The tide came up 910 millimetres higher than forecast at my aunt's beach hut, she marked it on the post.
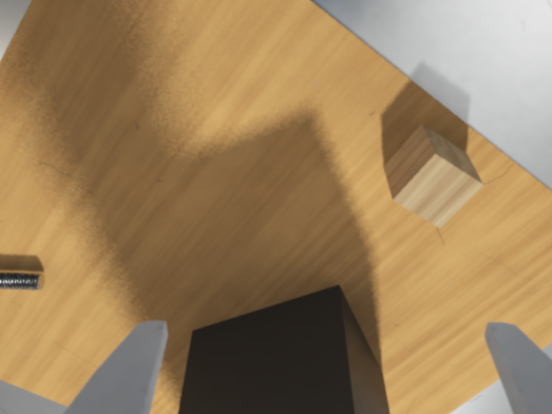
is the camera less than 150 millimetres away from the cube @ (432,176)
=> no
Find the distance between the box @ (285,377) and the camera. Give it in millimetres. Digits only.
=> 248
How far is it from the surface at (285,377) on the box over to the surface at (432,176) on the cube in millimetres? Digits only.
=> 106
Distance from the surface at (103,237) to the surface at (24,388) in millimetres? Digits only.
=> 121
